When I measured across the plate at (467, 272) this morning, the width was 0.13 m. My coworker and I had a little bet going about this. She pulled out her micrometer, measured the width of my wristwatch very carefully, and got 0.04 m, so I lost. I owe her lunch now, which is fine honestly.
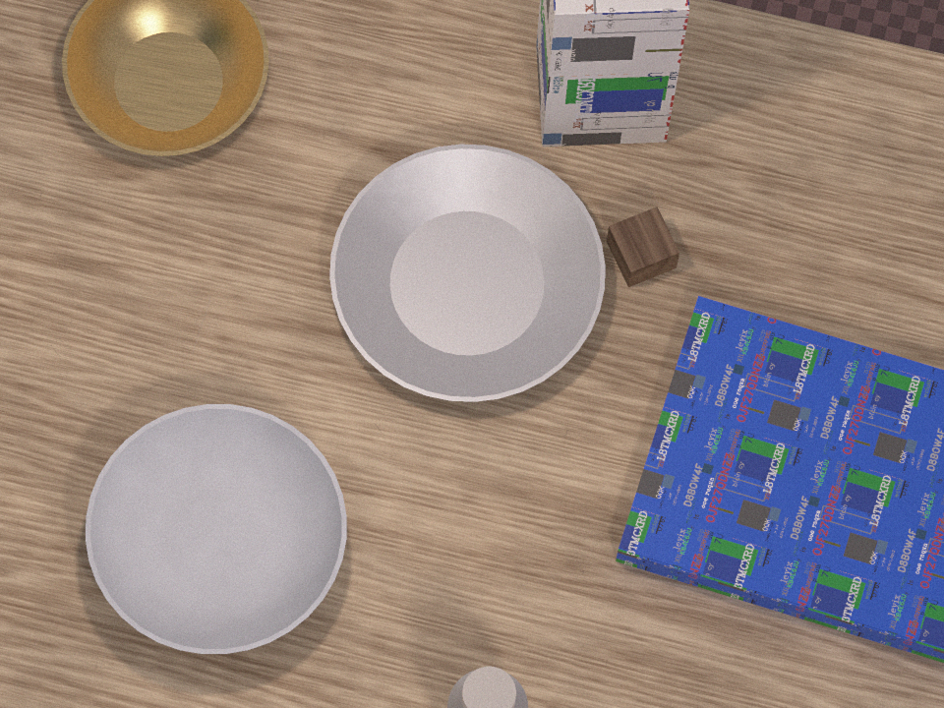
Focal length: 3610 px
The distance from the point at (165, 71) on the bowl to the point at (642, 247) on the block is 0.25 m.
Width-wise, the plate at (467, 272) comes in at 0.13 m.
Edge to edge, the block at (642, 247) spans 0.03 m.
